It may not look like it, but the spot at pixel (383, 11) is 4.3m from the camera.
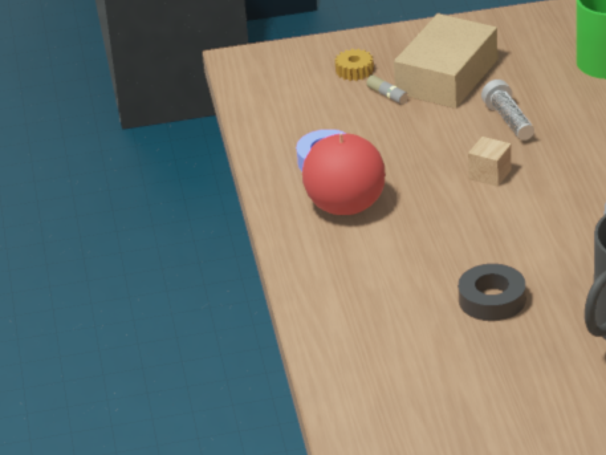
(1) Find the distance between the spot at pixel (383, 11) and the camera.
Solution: I'll go with the given 4.3m.
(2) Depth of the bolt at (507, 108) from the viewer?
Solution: It's 2.36m away.
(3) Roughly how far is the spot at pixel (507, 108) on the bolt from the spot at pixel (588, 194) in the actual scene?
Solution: I get 0.15m.
